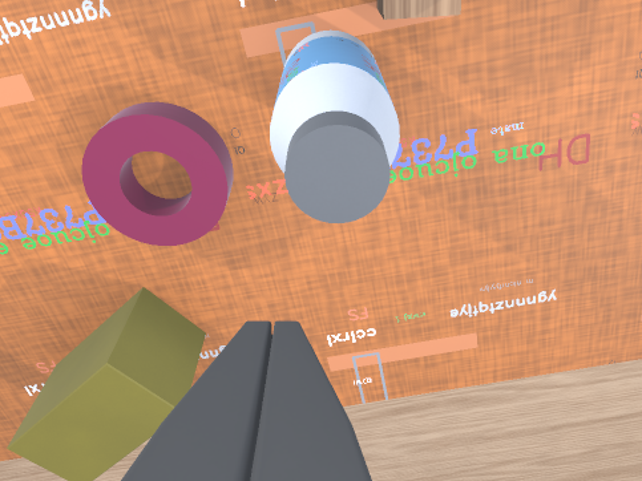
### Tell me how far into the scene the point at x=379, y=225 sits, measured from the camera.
Approx. 28.7 cm

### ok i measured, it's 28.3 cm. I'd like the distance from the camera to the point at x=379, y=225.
28.3 cm

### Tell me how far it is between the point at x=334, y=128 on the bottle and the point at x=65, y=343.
Approx. 24.5 cm

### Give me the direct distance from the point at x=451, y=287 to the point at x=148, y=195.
Approx. 16.6 cm

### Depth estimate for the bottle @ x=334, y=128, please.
Approx. 14.8 cm

